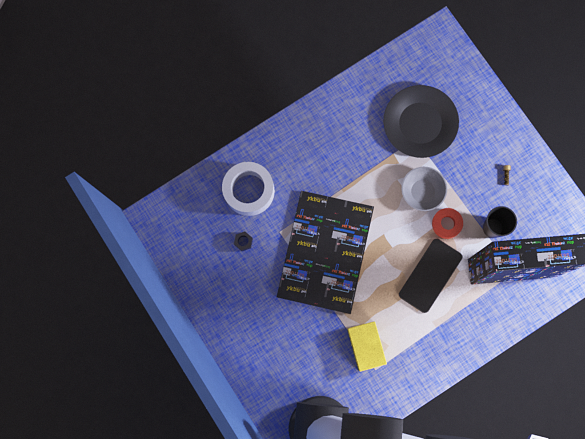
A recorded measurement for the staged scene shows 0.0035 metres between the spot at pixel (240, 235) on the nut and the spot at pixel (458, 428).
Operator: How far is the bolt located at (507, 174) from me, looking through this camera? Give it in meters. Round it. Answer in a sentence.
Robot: The depth is 2 metres.
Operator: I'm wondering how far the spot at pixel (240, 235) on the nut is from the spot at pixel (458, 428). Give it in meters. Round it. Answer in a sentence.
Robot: Roughly 1.1 metres. The 0.0035 metres figure must have the wrong number or unit.
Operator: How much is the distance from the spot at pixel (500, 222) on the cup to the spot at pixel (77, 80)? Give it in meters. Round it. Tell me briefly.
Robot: 1.5 metres
